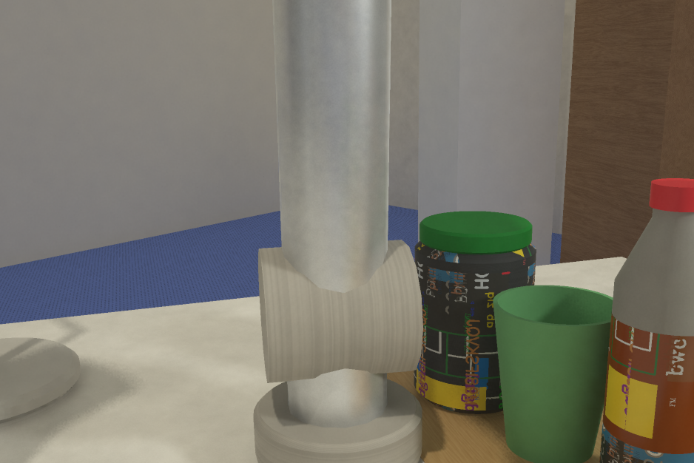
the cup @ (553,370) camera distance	0.45 metres
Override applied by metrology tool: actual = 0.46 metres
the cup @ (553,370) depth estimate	0.46 metres
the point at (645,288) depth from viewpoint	0.404 metres
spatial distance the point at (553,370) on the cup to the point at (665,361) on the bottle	0.074 metres
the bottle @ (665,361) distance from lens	0.404 metres
